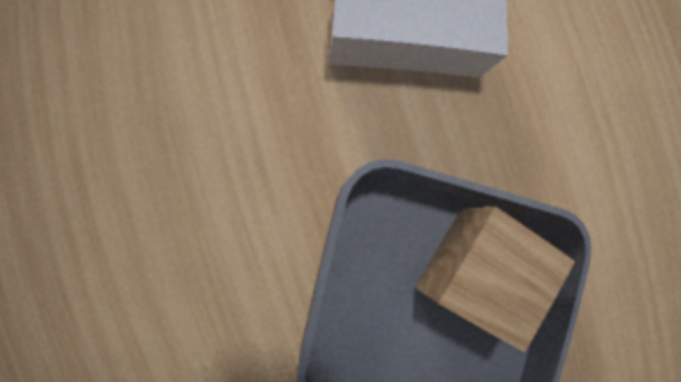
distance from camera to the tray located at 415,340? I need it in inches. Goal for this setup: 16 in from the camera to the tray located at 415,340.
It's about 7.9 in away.
